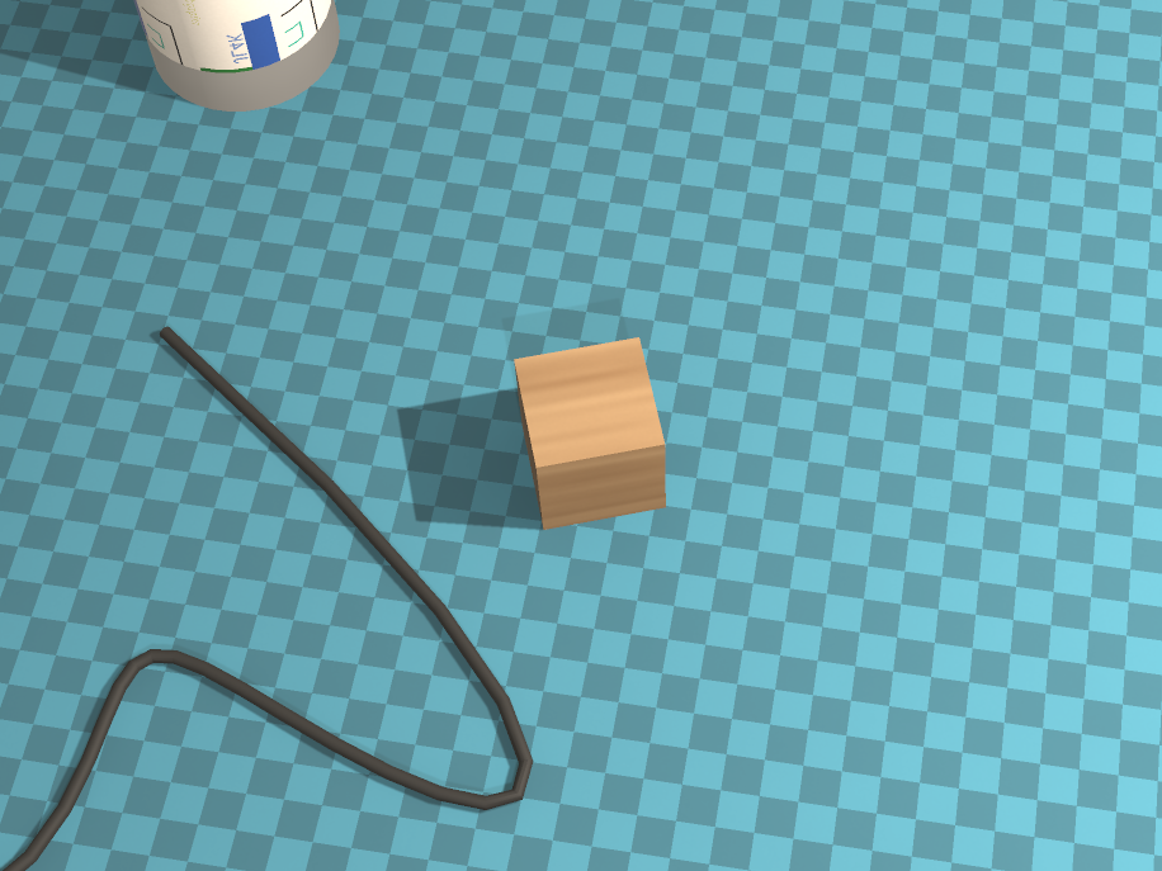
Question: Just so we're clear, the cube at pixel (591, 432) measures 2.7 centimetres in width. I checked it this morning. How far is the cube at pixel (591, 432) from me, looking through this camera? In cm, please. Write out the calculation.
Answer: Physical size ≈ 2.7 cm (given)
Edge pixels: (527, 444), (659, 420)
Size in pixels = √((659 - 527)² + (444 - 420)²) = 134 px
Focal length ≈ 2110 px
Distance from the camera = focal length × physical size / size in pixels = 2110 × 2.7 / 134 = 42.5 cm
